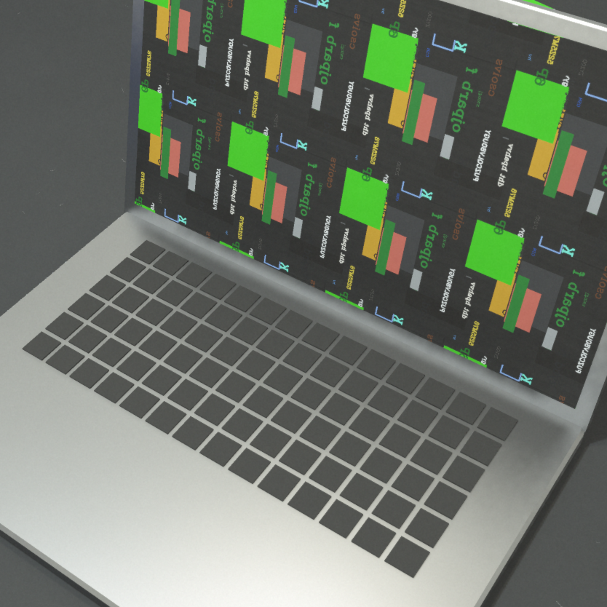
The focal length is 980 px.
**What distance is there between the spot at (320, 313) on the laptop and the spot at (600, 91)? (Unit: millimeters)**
The vector from the spot at (320, 313) on the laptop to the spot at (600, 91) has a length of 212 mm.

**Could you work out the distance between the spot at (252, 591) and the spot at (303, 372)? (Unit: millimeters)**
A straight line from the spot at (252, 591) to the spot at (303, 372) would be 136 mm long.

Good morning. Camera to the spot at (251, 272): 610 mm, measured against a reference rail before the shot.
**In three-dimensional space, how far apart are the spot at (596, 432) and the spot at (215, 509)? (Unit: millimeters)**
Between the spot at (596, 432) and the spot at (215, 509), the distance is 211 mm.

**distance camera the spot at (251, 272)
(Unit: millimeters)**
The spot at (251, 272) has a depth from the camera of 610 mm.

